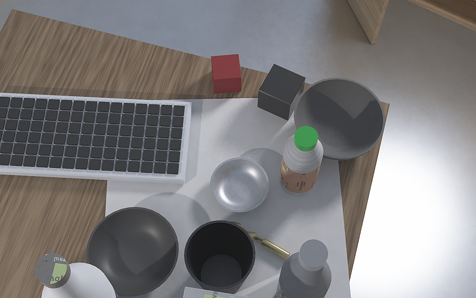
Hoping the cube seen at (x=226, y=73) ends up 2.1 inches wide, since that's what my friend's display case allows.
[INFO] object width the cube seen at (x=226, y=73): 1.7 inches
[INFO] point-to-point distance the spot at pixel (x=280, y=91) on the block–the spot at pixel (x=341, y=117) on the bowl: 4.2 inches
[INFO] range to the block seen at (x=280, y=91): 40.4 inches
